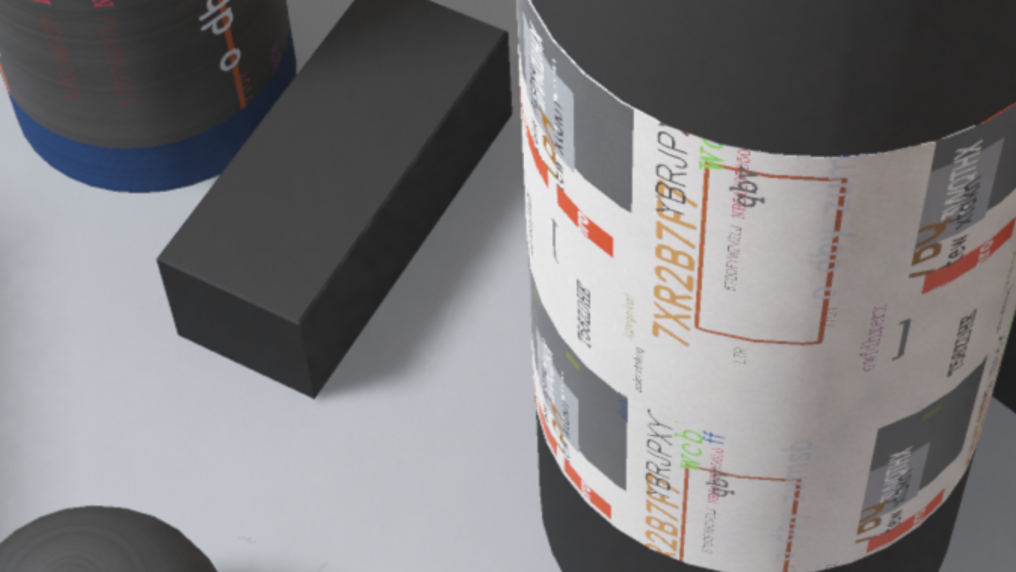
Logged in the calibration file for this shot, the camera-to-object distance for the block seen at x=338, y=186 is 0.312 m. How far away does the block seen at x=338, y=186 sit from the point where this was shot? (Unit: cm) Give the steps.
Distance: about 31.2 cm (given)
There's nothing to calculate: the depth is 31.2 cm.
